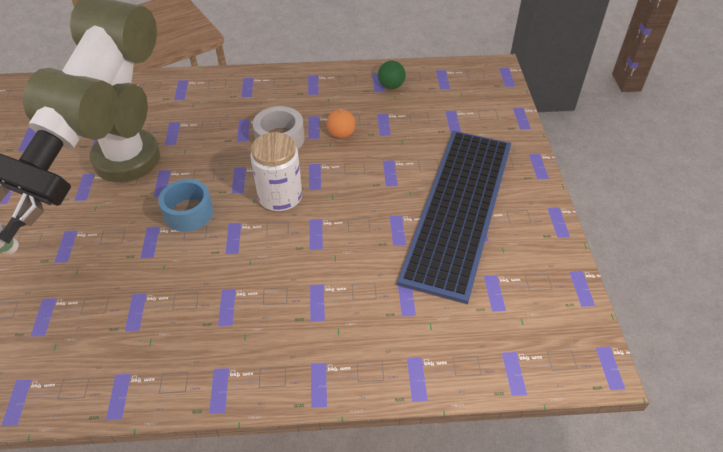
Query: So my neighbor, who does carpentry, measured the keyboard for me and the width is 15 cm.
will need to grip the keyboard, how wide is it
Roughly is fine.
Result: 15 cm
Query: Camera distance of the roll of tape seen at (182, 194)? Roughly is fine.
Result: 149 cm
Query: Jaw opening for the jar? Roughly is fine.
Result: 10 cm
